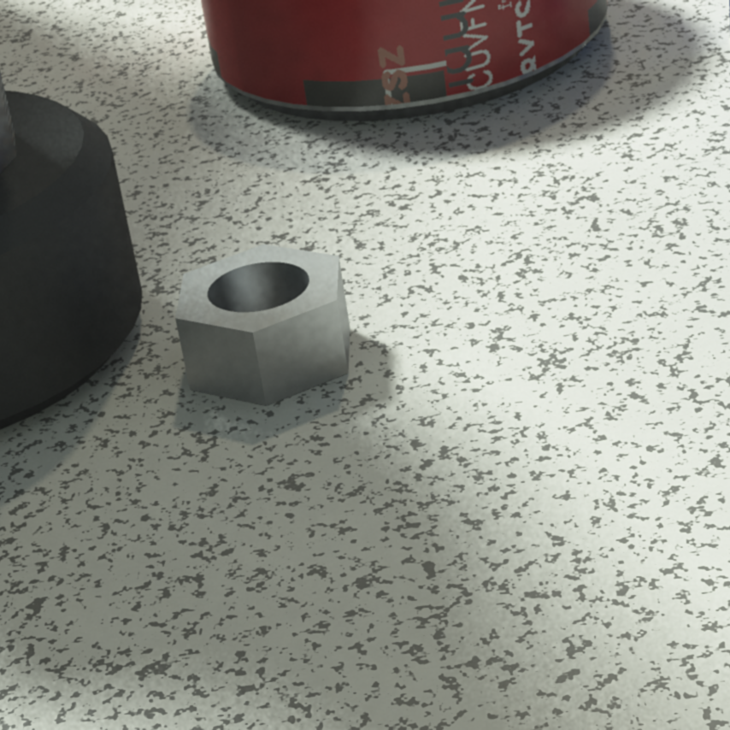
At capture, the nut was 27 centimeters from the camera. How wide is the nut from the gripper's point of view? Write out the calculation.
Distance from the camera = 27.0 cm (from the question)
Edges: (180, 338), (347, 312)
Size in the image = sqrt((347 - 180)^2 + (338 - 312)^2) = 169 px
Focal length ≈ 2000 px
Actual size = distance from the camera * size in the image / focal length = 27.0 * 169 / 2000 = 2.3 cm
